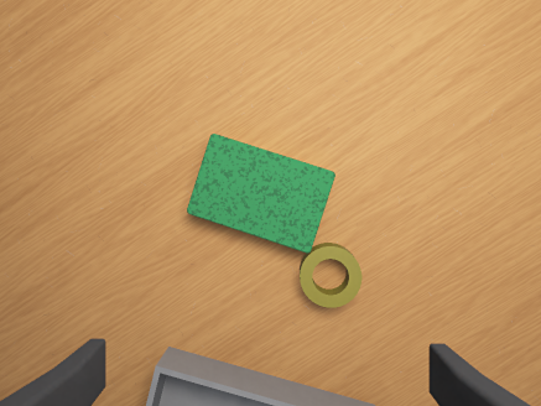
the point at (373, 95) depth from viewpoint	0.382 meters
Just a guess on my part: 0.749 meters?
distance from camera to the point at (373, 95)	0.382 meters
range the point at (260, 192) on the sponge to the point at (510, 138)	0.23 meters
